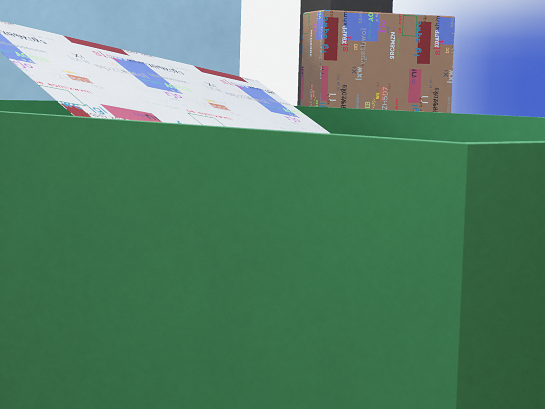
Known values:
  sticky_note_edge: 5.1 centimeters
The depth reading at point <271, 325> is 35.4 centimeters.
